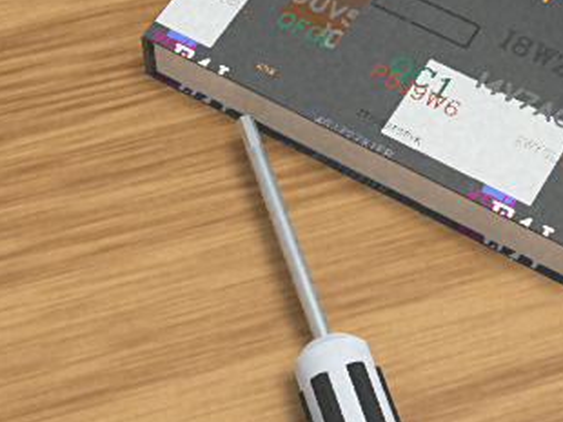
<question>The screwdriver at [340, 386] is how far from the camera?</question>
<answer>0.307 m</answer>
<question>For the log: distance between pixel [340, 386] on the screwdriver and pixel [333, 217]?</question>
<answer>0.06 m</answer>
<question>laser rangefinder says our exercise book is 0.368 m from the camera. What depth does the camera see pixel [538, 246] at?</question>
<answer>0.339 m</answer>
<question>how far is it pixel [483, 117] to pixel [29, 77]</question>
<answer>0.127 m</answer>
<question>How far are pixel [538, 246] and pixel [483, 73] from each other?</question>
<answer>0.049 m</answer>
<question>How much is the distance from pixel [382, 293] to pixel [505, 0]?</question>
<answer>0.089 m</answer>
